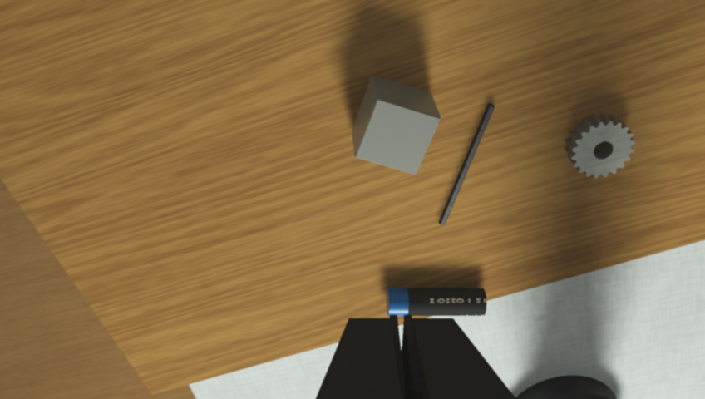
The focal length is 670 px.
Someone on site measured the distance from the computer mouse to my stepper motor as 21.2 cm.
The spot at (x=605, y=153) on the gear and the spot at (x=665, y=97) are 4.6 cm apart.
